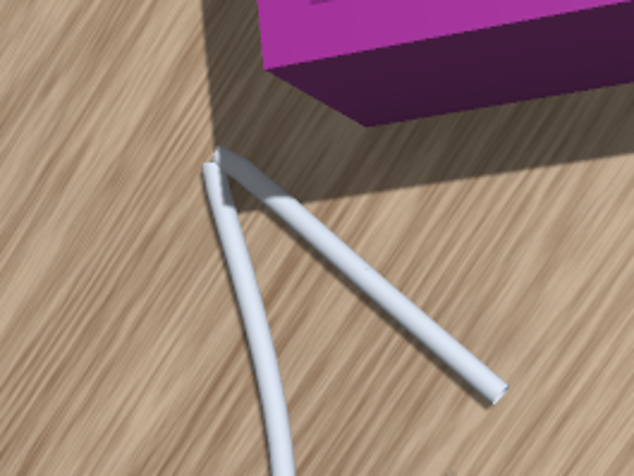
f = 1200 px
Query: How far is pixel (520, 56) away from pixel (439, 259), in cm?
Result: 4 centimeters
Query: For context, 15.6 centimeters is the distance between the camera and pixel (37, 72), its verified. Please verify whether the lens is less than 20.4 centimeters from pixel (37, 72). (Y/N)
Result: Y
